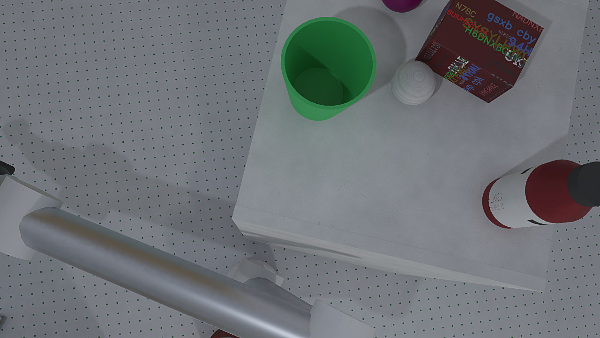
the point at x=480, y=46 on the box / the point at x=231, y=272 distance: 691 millimeters
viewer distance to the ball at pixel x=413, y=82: 495 millimeters
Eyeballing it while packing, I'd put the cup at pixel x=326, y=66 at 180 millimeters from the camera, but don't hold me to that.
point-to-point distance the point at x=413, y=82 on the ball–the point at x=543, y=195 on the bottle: 146 millimeters
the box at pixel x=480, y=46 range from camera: 488 millimeters
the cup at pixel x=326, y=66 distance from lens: 523 millimeters
